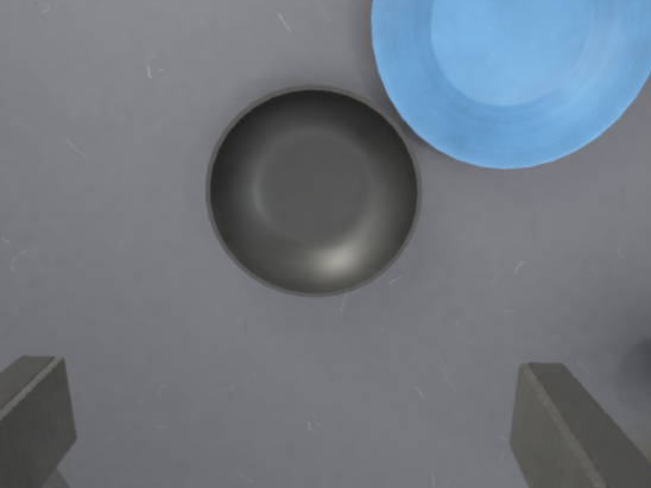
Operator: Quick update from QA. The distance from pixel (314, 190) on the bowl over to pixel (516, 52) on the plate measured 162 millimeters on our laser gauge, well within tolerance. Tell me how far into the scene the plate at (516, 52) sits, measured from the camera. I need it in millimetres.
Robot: That's 350 millimeters.
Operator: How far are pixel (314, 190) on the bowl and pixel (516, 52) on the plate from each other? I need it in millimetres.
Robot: According to the information above, 162 millimeters.
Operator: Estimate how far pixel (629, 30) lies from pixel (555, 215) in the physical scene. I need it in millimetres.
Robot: I get 128 millimeters.
